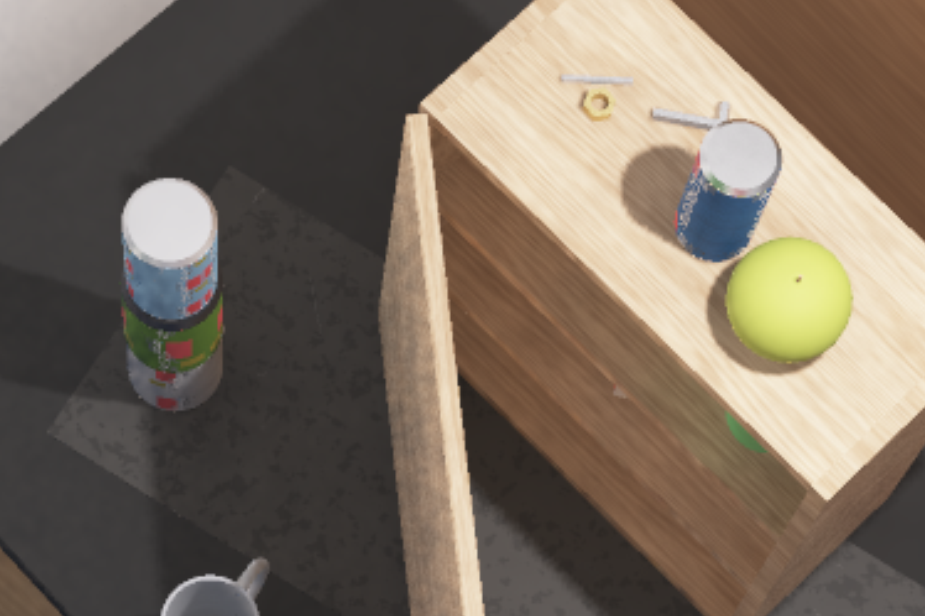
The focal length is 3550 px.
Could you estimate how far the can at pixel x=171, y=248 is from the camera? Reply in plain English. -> Estimated at 2.44 m.
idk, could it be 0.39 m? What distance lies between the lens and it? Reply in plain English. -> Roughly 2.44 m from the viewpoint.
